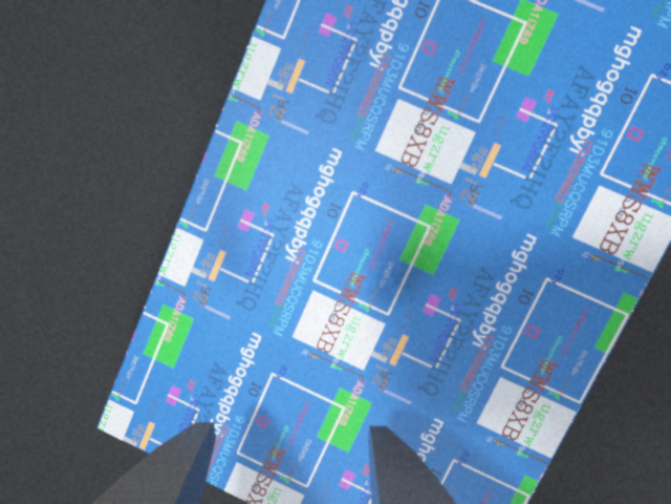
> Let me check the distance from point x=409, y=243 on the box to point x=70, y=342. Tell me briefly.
Close to 14.6 cm.
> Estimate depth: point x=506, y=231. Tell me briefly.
The depth is 12.6 cm.
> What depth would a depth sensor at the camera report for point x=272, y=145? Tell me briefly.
Estimated at 13 cm.
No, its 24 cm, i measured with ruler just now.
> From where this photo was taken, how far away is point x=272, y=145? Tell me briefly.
You said it's 24 cm.
